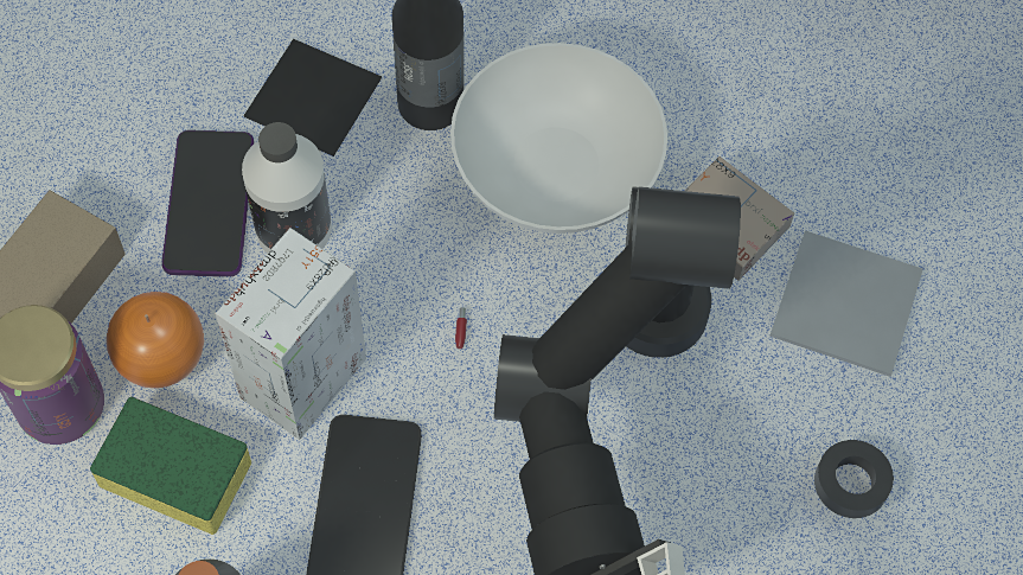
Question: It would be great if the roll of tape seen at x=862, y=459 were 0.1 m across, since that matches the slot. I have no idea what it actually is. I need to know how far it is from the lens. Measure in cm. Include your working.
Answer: Actual span ≈ 6.0 cm
Edge pixels: (819, 462), (888, 496)
Apparent span = √((888 - 819)² + (496 - 462)²) = 77 px
Focal length ≈ 1840 px
Depth = focal length × actual span / apparent span = 1840 × 6.0 / 77 = 143.4 cm
